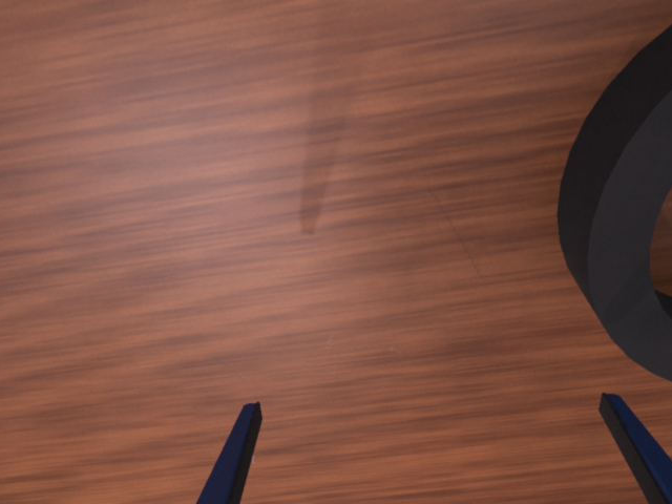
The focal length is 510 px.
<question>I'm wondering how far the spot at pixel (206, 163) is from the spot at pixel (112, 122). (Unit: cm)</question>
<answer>Approximately 2.5 cm</answer>
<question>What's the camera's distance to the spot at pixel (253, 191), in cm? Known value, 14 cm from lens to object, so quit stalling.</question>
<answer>14 cm</answer>
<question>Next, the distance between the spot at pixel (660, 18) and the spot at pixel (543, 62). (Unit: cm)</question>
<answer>Approximately 2.7 cm</answer>
